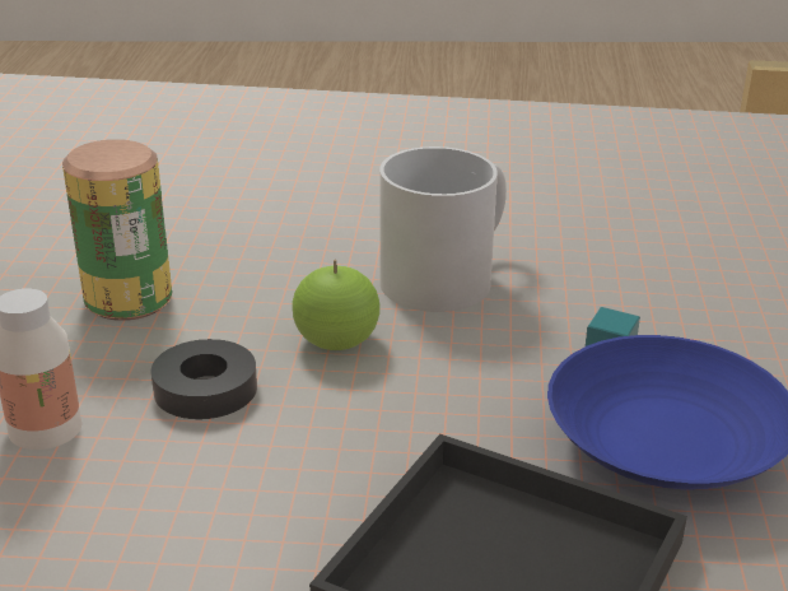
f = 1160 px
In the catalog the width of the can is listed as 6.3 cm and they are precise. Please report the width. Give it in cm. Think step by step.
True size = 6.3 cm (as stated)
Answer: 6.3 cm
